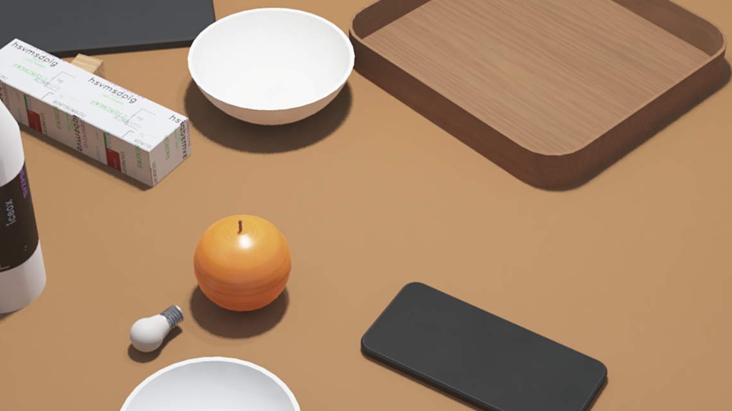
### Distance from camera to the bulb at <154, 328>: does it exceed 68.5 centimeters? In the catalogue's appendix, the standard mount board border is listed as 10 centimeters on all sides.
Yes

